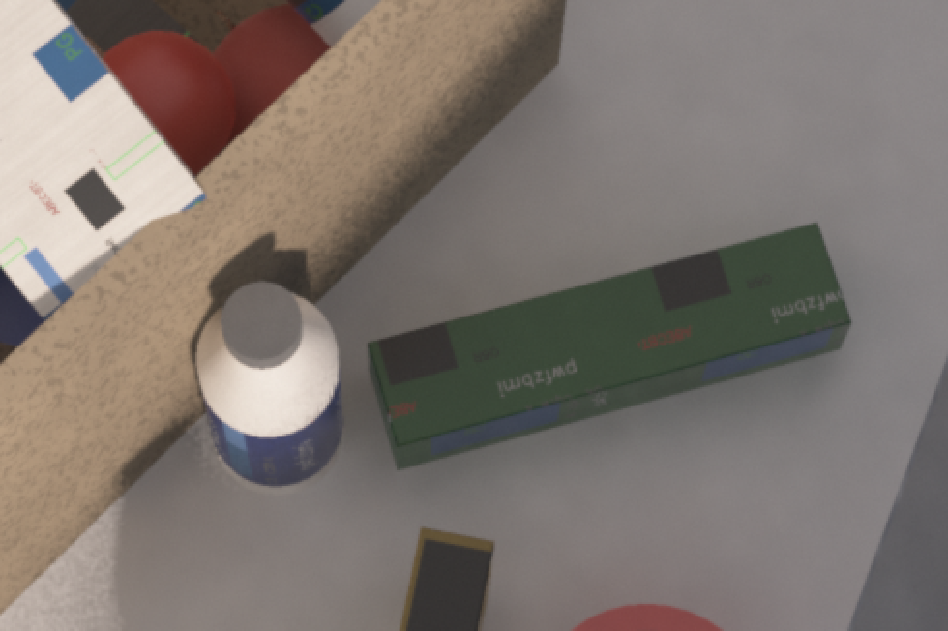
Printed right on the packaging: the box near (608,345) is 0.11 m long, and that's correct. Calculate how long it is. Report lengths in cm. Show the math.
Physical size = 11.0 cm (given)
There's nothing to calculate: the length is 11.0 cm.
